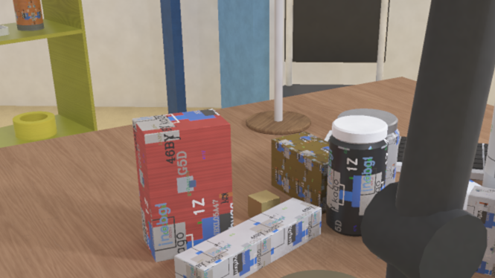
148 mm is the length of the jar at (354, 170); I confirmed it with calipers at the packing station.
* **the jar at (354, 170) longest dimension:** 148 mm
